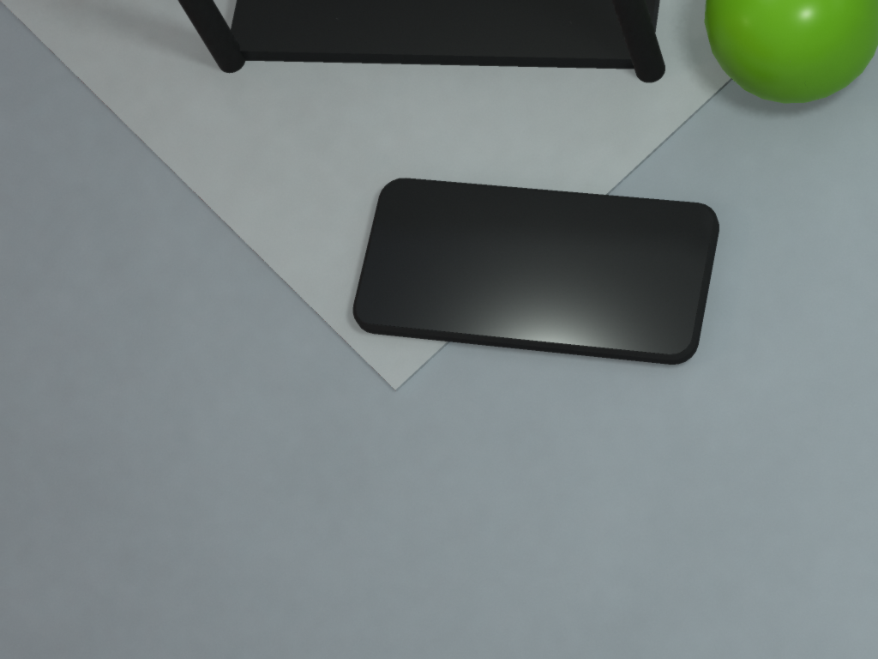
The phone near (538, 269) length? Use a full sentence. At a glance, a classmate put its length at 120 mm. Along its longest axis, the phone near (538, 269) measures 156 mm.
